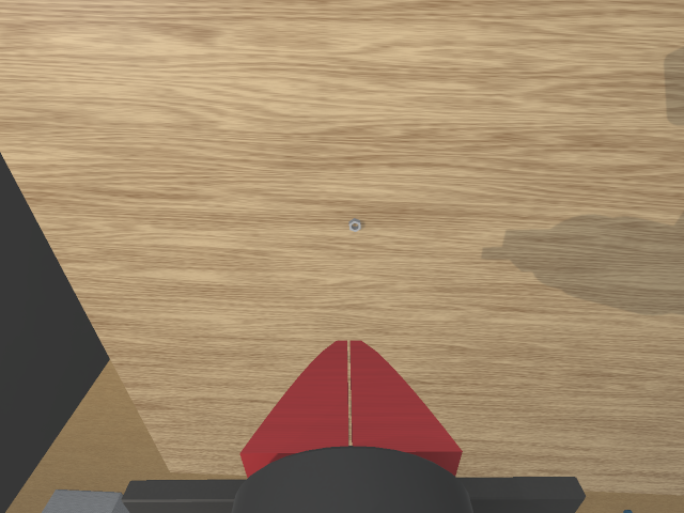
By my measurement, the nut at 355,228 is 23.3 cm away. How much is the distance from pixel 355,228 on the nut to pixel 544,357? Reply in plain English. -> Taking depth into account, pixel 355,228 on the nut and pixel 544,357 are 20.5 cm apart.
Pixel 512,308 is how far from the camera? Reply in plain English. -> Measured from the camera, pixel 512,308 is 27.2 cm away.
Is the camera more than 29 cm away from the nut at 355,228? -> No.
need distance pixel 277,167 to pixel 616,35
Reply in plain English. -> The vector from pixel 277,167 to pixel 616,35 has a length of 18.1 cm.
